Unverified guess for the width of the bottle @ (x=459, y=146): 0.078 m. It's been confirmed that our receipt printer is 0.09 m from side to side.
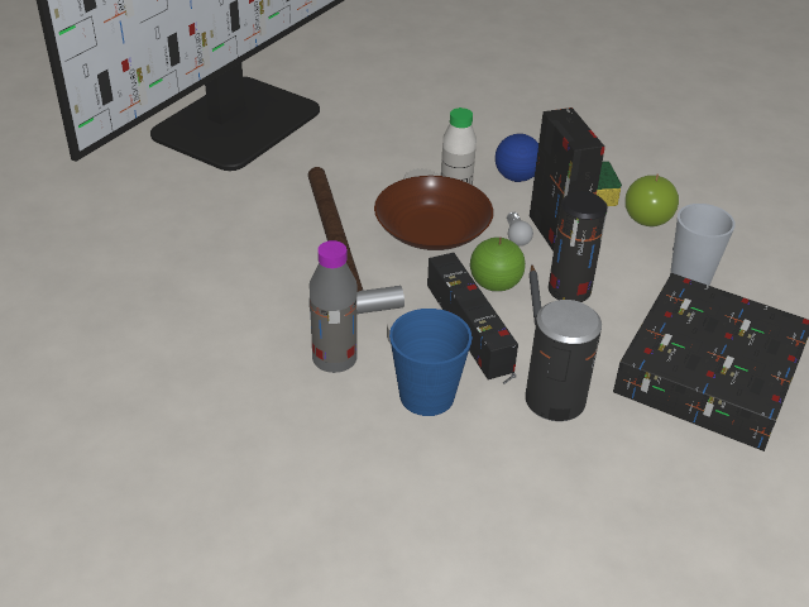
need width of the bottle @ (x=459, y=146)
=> 0.043 m
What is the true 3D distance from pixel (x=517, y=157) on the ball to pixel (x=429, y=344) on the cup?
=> 0.389 m
